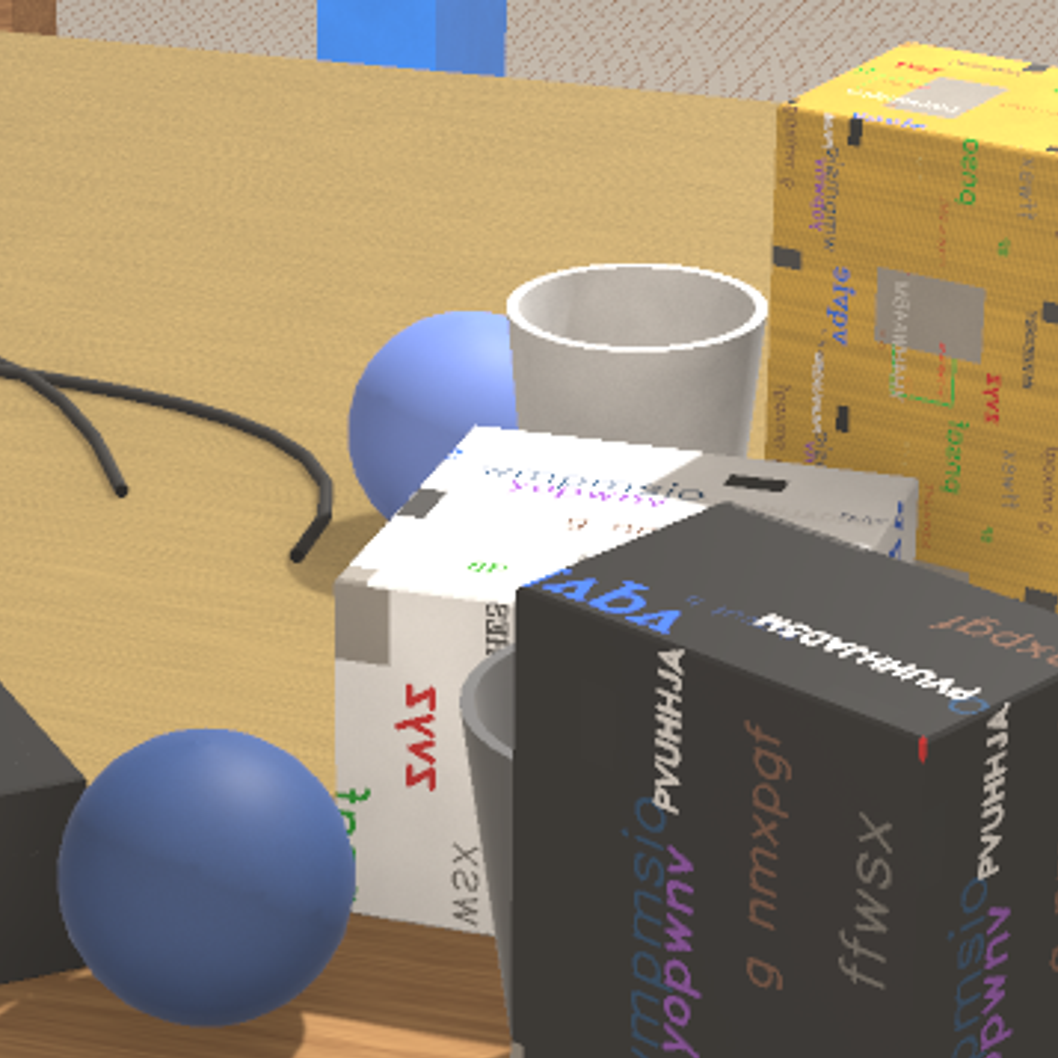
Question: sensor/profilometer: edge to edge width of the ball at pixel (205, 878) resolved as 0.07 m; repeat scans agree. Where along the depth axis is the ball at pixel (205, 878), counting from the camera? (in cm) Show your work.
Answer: Real size = 7.0 cm (as stated)
Edge pixels: (101, 772), (311, 982)
Size in pixels = √((311 - 101)² + (982 - 772)²) = 297 px
Focal length ≈ 4450 px
Distance = focal length · real size / size in pixels = 4450 · 7.0 / 297 = 104.9 cm
